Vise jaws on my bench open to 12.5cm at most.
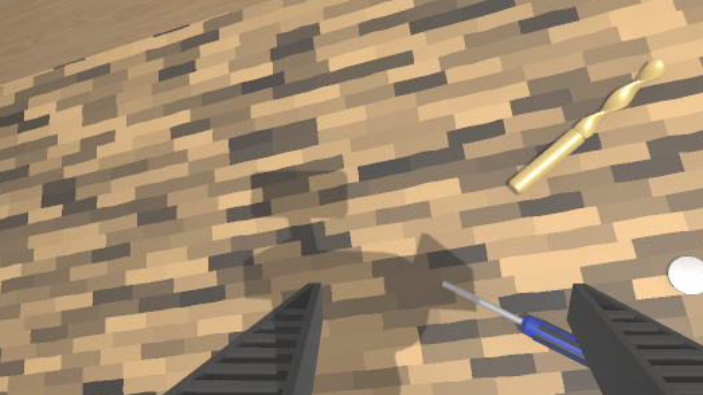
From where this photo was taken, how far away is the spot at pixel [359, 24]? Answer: Around 40.4cm.
